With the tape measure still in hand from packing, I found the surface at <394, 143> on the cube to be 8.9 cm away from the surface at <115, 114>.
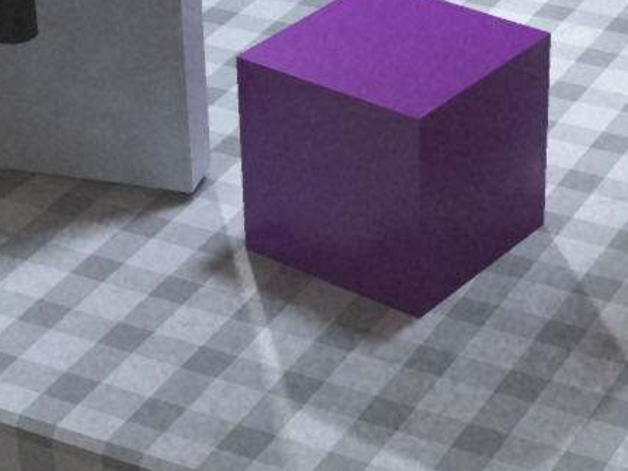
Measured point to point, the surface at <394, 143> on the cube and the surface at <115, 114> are 8.9 cm apart.
